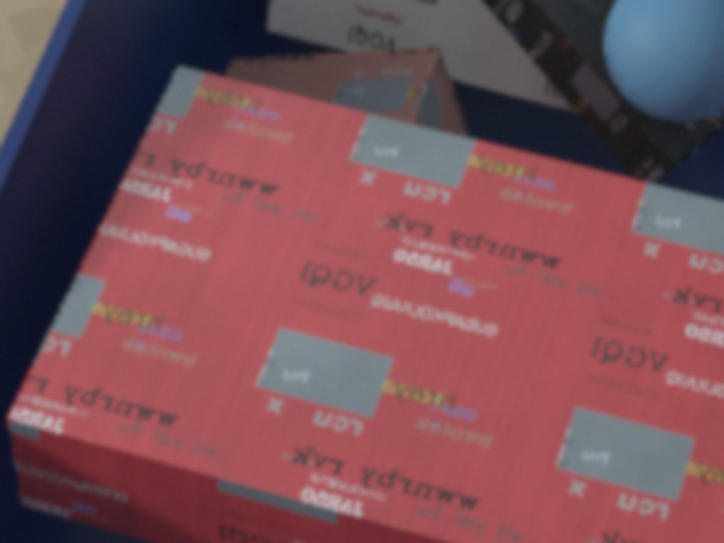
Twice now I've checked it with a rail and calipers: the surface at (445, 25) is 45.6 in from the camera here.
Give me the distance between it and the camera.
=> 45.6 in
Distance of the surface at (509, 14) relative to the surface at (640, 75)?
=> 3.7 in
